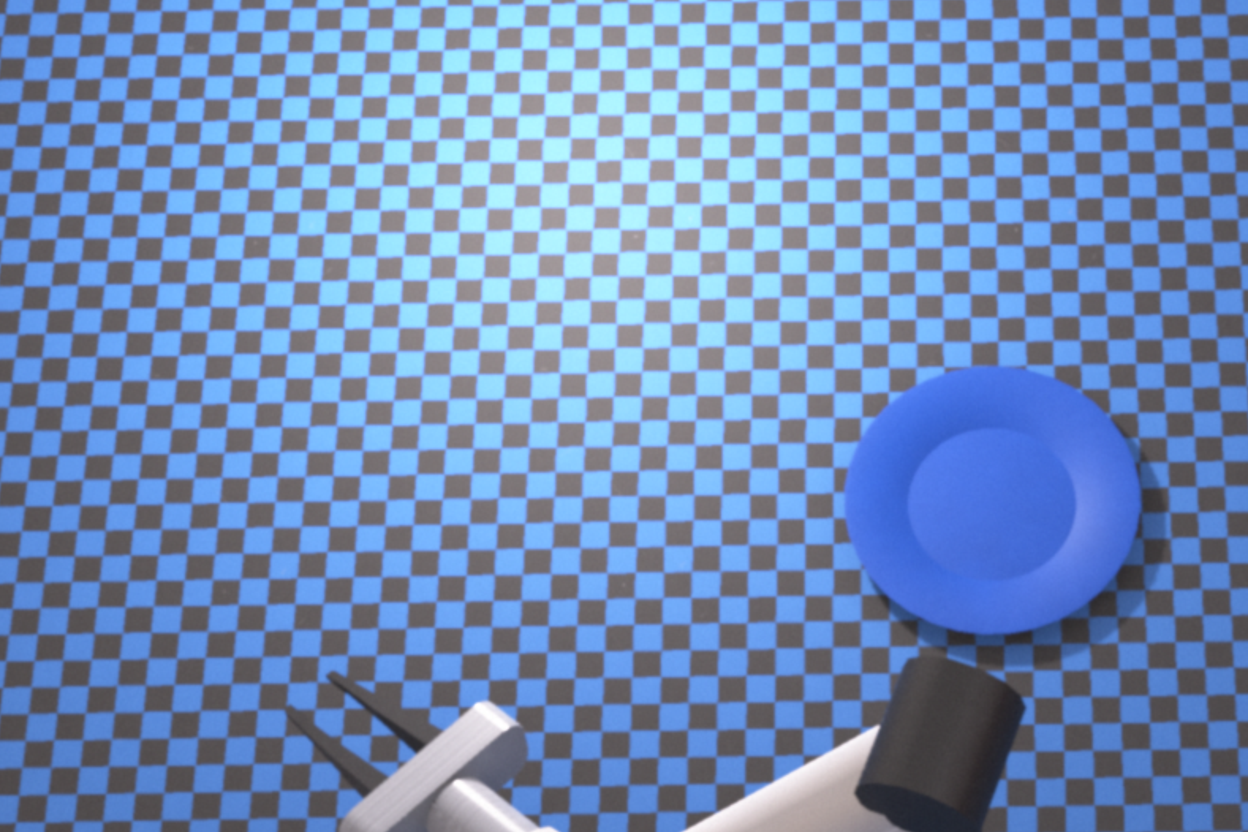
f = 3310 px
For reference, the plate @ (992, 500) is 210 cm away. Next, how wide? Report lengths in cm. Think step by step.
Distance from the camera = 210.0 cm (as stated)
Edge pixels: (845, 500), (1139, 500)
Span in pixels = 1139 - 845 = 294 px
Actual span = distance from the camera · span in pixels / focal length = 210.0 · 294 / 3310 = 18.7 cm
